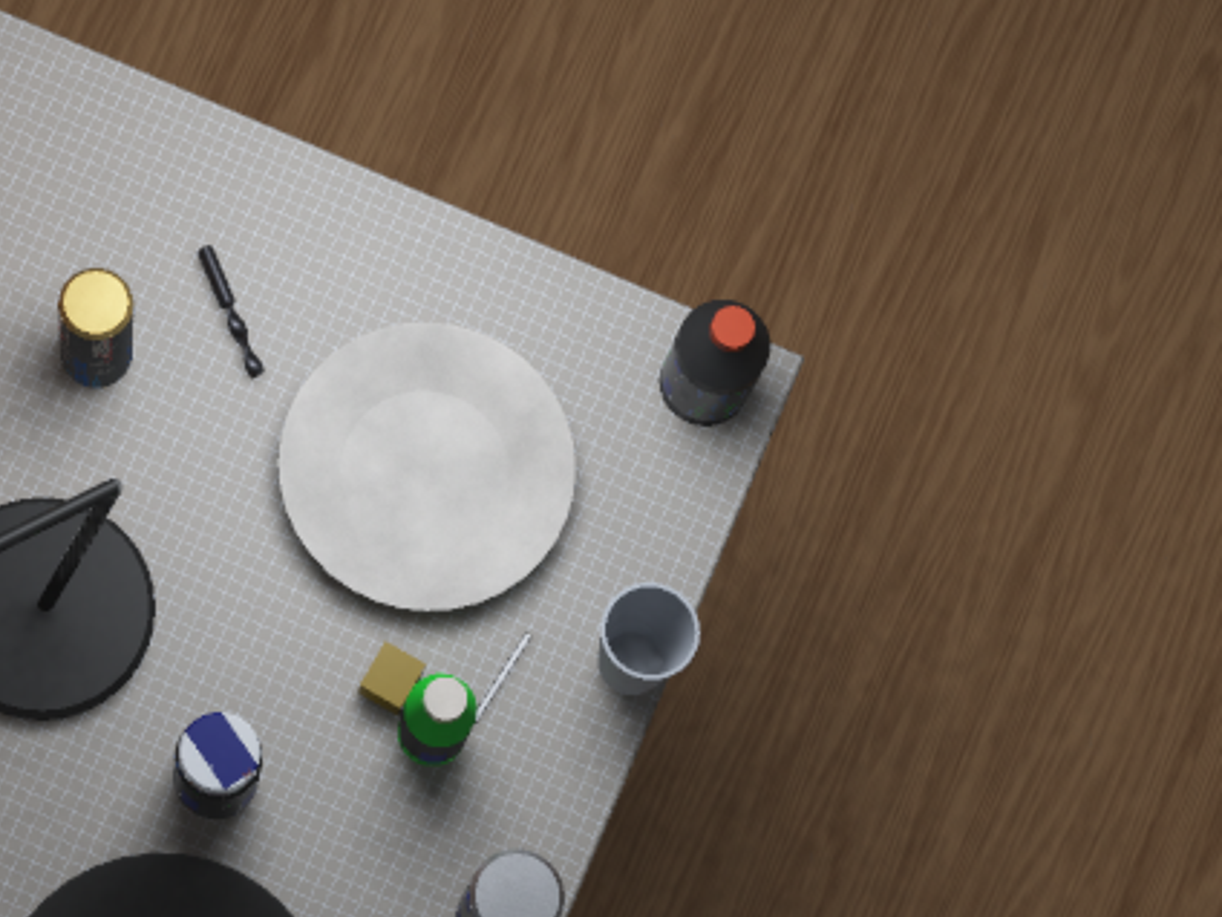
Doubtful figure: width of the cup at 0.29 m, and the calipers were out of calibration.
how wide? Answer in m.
About 0.08 m
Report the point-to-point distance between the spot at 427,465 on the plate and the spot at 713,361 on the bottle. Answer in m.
About 0.23 m
